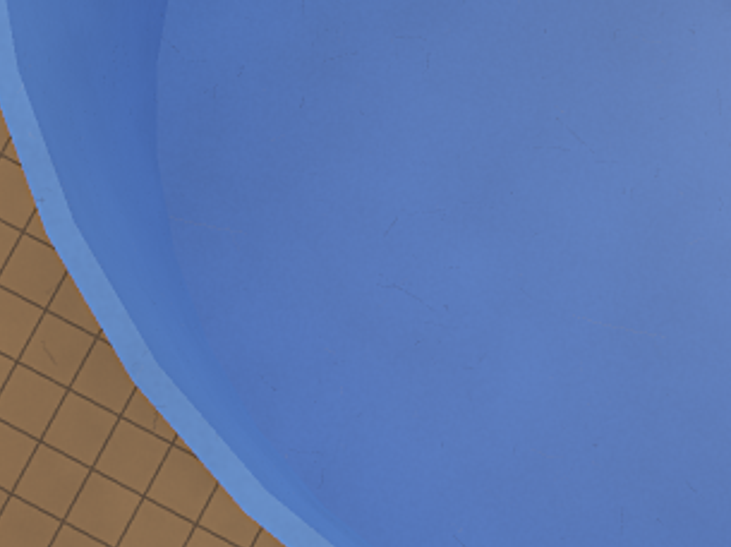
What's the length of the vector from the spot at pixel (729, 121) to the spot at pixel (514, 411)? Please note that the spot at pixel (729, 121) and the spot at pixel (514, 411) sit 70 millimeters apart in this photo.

You said it's 70 millimeters.

